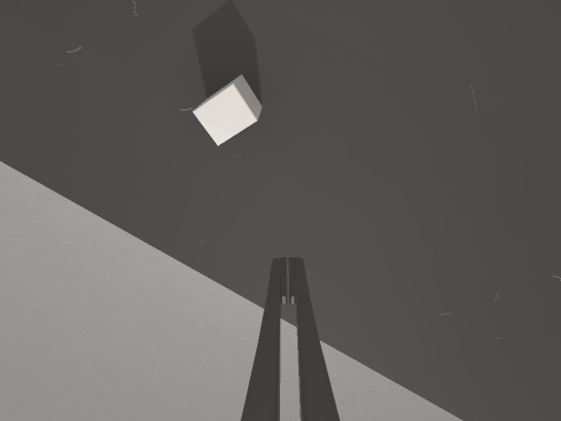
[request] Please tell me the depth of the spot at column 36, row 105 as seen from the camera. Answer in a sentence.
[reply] The distance from the camera to the spot at column 36, row 105 is 231 mm.
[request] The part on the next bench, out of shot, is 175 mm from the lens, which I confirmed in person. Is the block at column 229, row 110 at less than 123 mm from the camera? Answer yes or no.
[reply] No
